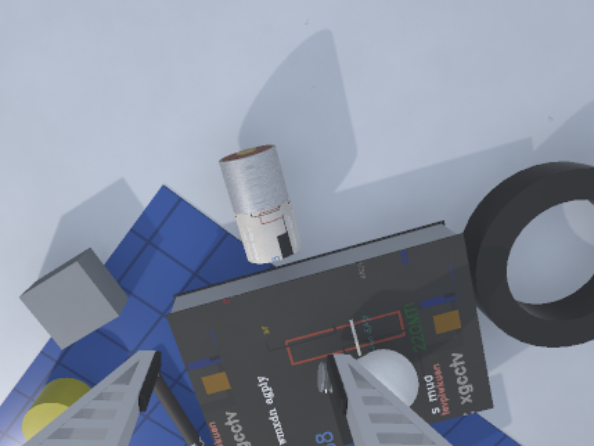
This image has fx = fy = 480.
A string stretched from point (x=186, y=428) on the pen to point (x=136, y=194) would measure 16 cm.
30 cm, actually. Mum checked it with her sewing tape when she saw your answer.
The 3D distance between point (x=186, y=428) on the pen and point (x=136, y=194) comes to 30 cm.
